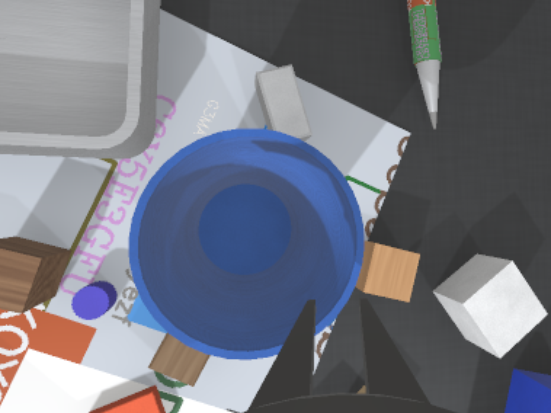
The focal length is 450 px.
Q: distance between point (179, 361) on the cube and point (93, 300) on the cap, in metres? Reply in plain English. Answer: About 0.054 metres.
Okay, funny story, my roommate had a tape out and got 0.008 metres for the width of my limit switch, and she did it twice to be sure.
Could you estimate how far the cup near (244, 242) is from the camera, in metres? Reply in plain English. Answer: 0.273 metres or so.
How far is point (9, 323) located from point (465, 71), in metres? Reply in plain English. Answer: Approximately 0.311 metres.
